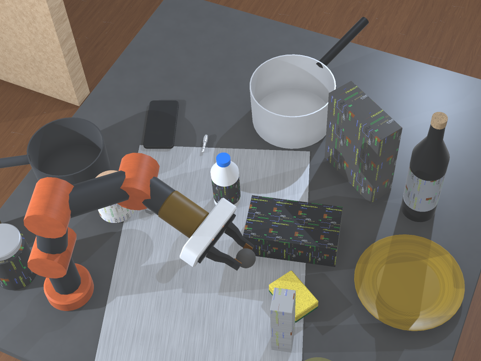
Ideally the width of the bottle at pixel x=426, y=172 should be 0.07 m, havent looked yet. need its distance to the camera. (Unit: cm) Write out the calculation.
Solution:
Physical size ~ 7.4 cm
Edge pixels: (410, 161), (445, 171)
Size in the image = sqrt((445 - 410)**2 + (171 - 161)**2) = 36 px
Focal length ~ 770 px
Depth = focal length * physical size / size in the image = 770 * 7.4 / 36 = 158.3 cm
